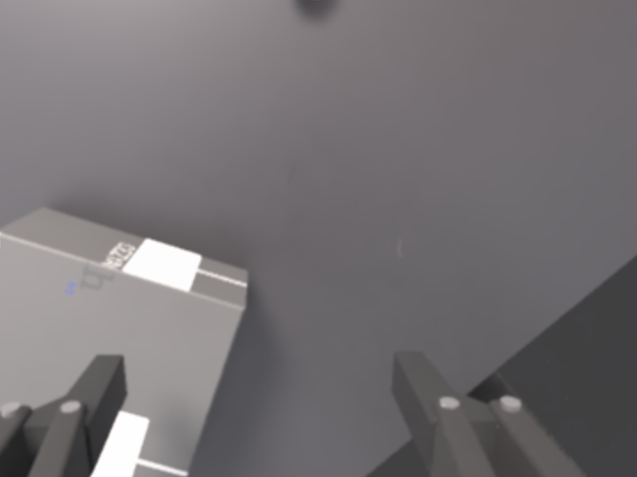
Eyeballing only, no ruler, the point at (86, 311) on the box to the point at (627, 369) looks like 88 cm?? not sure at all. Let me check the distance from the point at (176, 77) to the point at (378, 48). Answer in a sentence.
Taking depth into account, the point at (176, 77) and the point at (378, 48) are 8.2 cm apart.
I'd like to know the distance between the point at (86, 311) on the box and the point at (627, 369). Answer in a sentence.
Measured point to point, the point at (86, 311) on the box and the point at (627, 369) are 125.5 cm apart.
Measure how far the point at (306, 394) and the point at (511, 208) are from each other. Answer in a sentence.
Measured in 3D, the distance from the point at (306, 394) to the point at (511, 208) is 12.6 cm.
